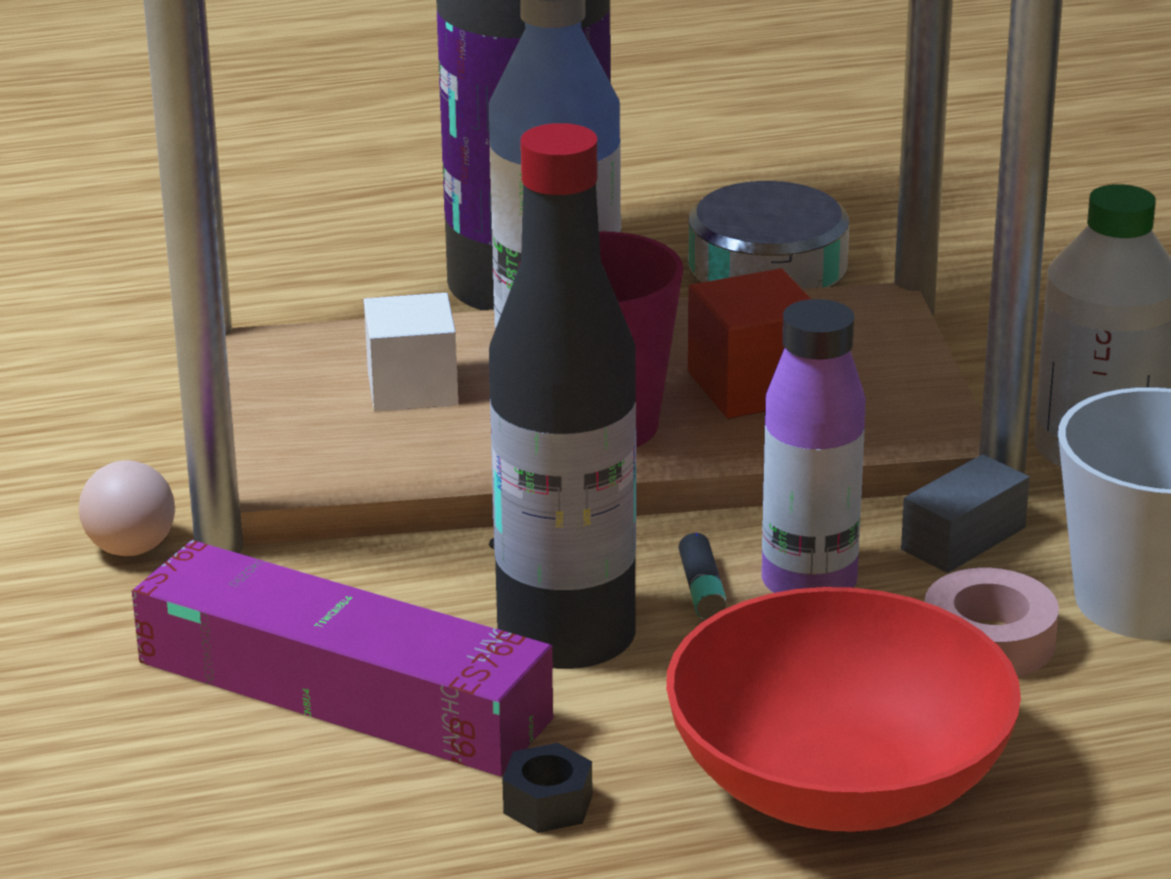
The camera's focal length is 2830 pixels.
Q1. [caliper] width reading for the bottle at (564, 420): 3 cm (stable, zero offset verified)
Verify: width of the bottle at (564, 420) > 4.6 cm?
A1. no

